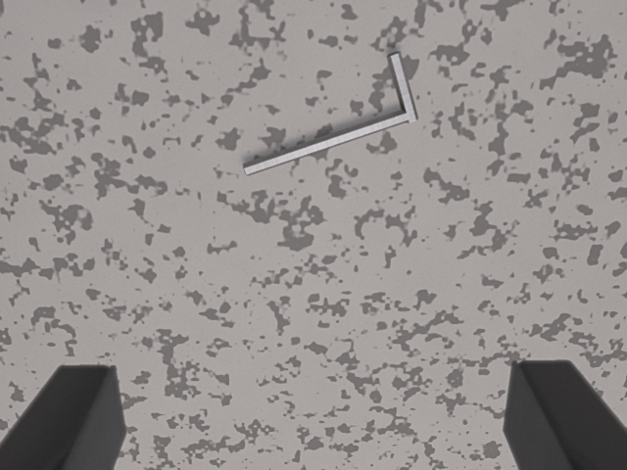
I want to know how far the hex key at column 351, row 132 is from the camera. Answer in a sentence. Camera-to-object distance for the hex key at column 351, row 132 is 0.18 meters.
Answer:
That's 0.18 meters.
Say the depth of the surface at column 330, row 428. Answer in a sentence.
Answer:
It's 0.227 meters away.
